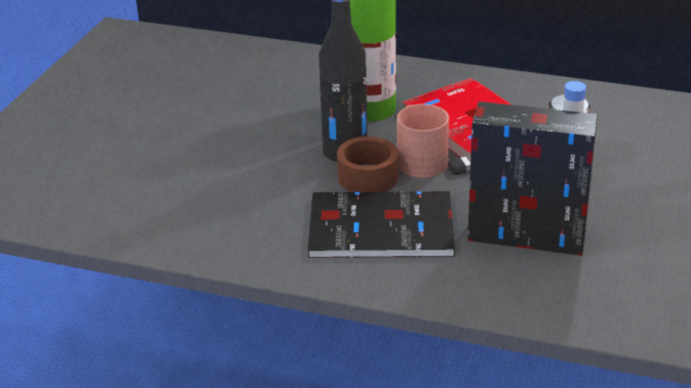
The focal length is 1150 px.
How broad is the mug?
Around 0.08 meters across.

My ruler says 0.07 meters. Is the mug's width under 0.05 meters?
no

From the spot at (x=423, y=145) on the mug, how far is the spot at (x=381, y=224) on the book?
It comes to 0.14 meters.

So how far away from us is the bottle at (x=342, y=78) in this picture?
It's 1.58 meters away.

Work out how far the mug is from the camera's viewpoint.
1.59 meters from the camera.

